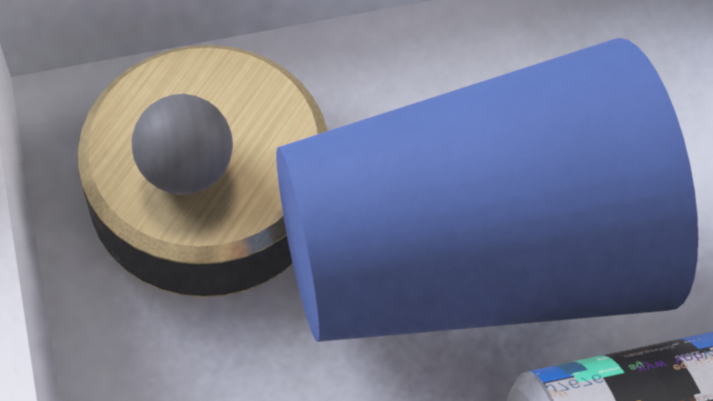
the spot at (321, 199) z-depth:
40 cm
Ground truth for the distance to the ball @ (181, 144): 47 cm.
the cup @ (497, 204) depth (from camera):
43.3 cm
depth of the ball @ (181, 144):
47 cm
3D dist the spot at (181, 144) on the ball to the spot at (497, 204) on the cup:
11.1 cm
